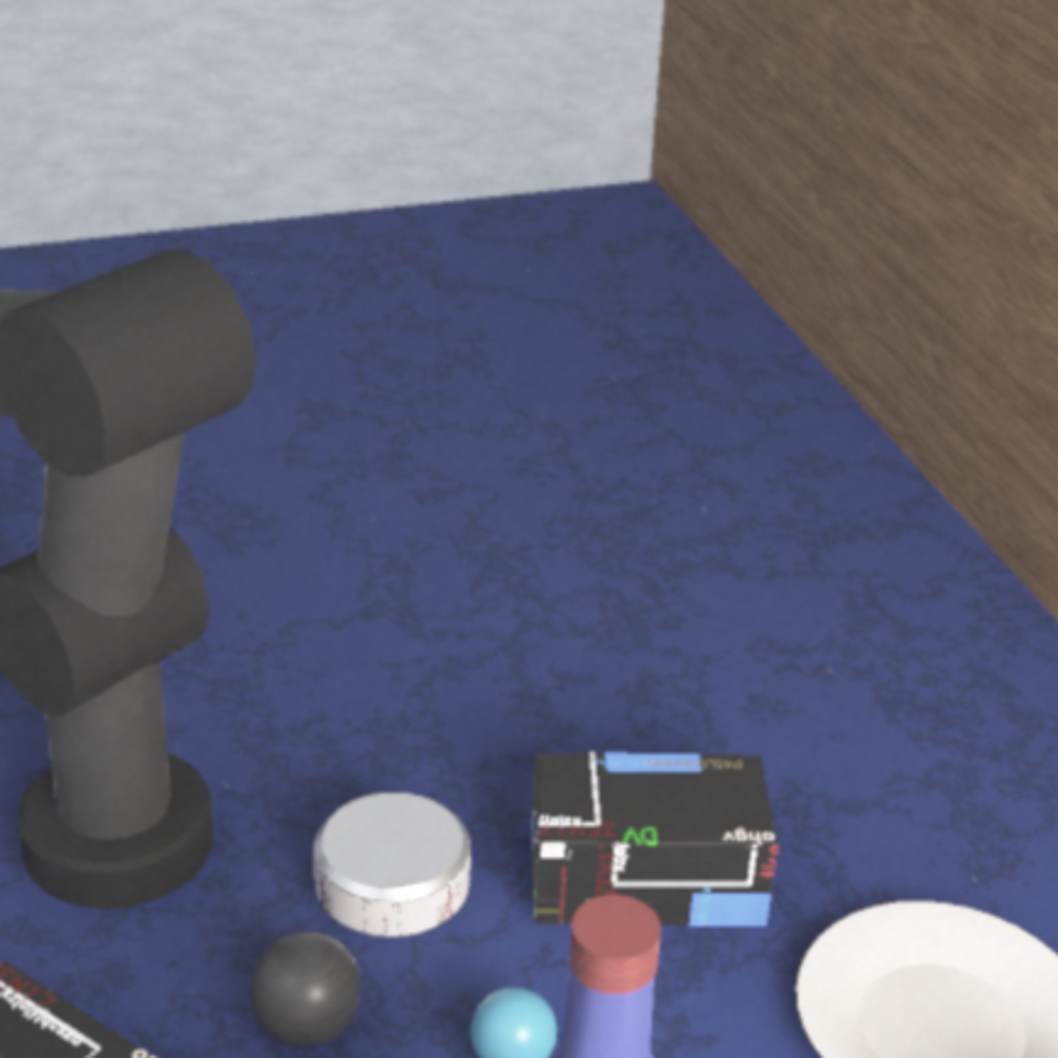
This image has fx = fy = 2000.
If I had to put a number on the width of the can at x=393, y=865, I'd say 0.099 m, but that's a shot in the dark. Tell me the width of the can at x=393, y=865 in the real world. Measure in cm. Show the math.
Depth ≈ 108.2 cm
Edges: (317, 864), (468, 864)
Span in the image = 468 − 317 = 151 px
Physical span = depth × span in the image ÷ focal length = 108.2 × 151 ÷ 2000 = 8.2 cm
